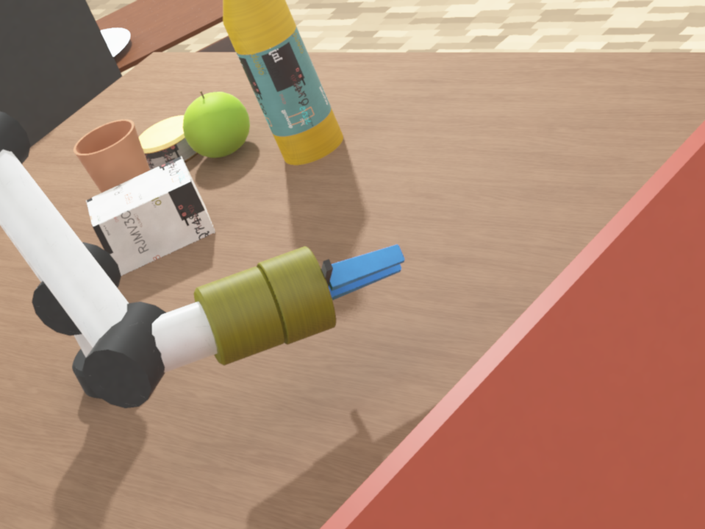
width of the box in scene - 0.4 ft.
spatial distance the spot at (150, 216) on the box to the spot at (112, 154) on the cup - 0.4 ft.
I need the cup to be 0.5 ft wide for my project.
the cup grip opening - 0.2 ft.
